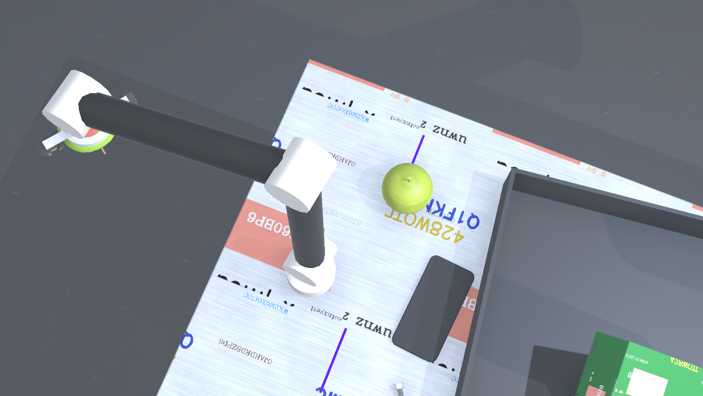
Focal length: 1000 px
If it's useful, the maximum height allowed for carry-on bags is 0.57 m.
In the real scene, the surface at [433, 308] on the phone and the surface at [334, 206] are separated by 0.2 m, point to point.
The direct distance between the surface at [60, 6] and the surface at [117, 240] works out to 0.57 m.
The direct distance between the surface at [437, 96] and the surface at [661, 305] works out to 0.93 m.
